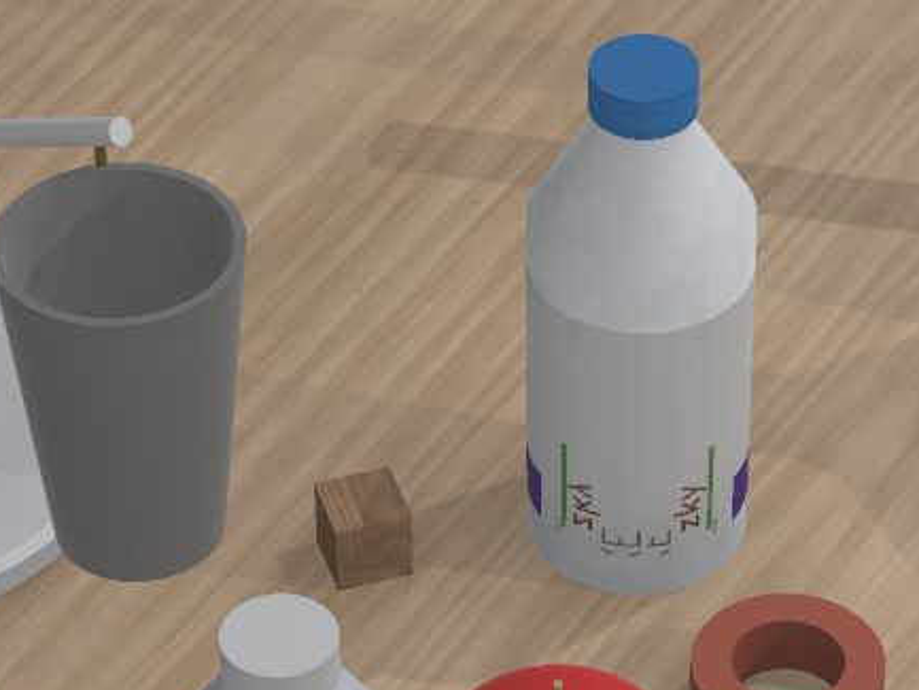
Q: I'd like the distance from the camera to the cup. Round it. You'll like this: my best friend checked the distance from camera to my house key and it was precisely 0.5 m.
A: 1.2 m
